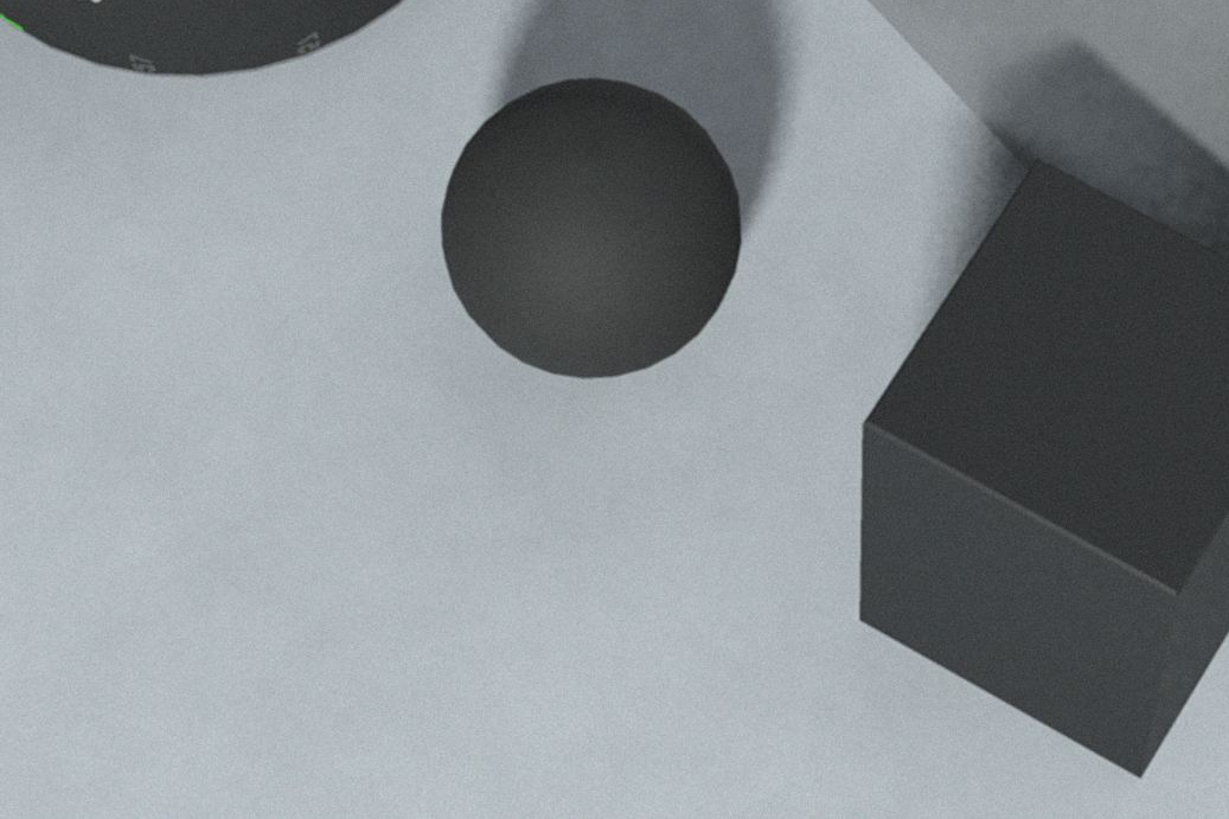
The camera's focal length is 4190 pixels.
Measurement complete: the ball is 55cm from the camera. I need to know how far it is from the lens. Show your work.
Distance from the camera = 55.0 cm, as given
So the depth is 55.0 cm.
